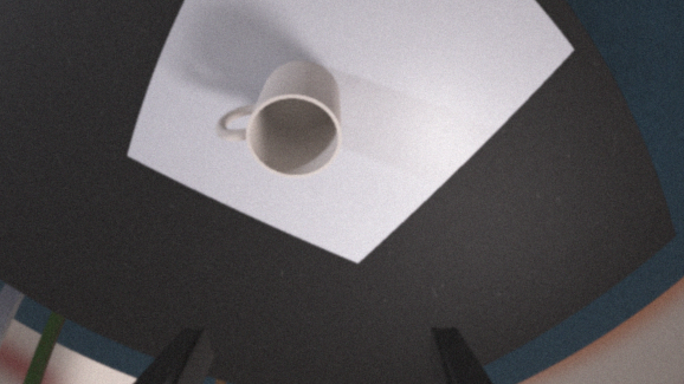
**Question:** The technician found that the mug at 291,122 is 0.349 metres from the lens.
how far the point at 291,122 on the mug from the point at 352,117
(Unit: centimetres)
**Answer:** 6.2 centimeters

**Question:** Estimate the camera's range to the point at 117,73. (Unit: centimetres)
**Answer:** 30.6 centimeters

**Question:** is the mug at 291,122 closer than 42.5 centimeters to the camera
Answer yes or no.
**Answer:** Yes

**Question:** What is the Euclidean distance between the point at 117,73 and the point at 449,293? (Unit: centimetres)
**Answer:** 57.9 centimeters

